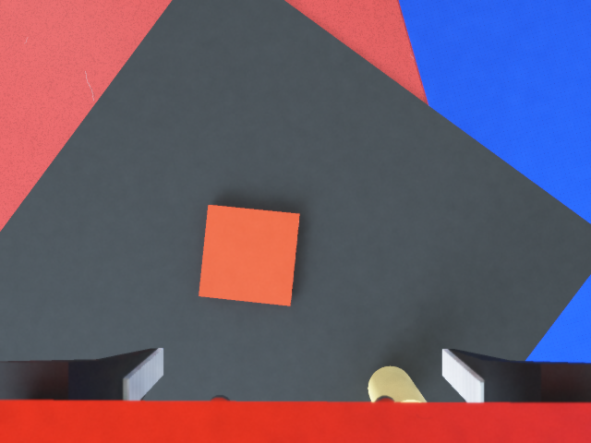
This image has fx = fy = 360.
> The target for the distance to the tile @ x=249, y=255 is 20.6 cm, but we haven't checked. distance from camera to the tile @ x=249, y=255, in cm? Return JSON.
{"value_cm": 26.5}
